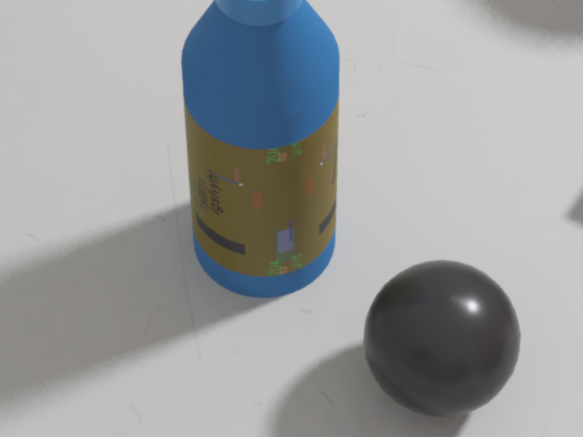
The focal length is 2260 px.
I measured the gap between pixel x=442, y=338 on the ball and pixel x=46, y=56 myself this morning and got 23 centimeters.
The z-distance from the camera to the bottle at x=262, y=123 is 76 centimeters.
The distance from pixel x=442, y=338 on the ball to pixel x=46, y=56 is 23 centimeters.
